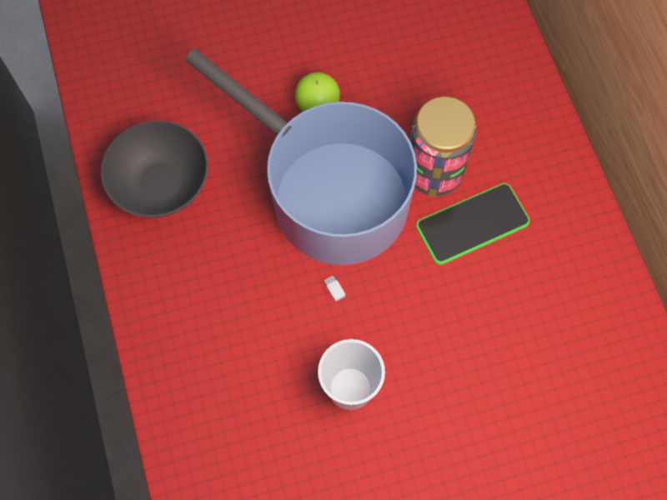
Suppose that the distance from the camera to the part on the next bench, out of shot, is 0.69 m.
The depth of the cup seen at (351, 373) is 1.26 m.
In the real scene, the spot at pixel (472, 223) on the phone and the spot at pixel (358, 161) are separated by 0.19 m, point to point.
